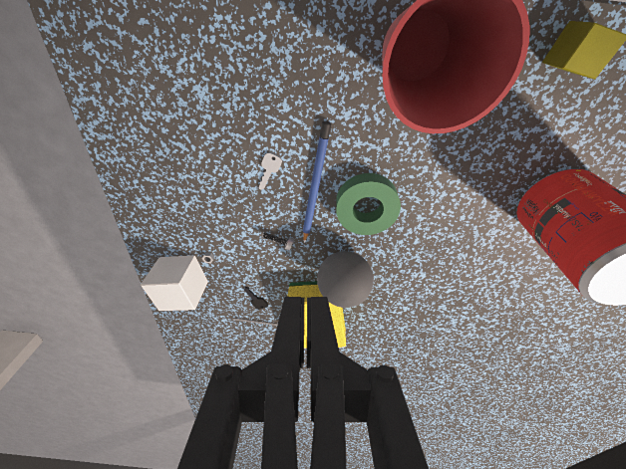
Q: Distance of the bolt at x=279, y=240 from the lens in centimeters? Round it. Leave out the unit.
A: 35
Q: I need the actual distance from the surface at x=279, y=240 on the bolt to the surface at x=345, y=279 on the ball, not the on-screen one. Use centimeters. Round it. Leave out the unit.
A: 9
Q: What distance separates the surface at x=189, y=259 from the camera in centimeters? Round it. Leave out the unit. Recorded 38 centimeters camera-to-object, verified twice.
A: 38
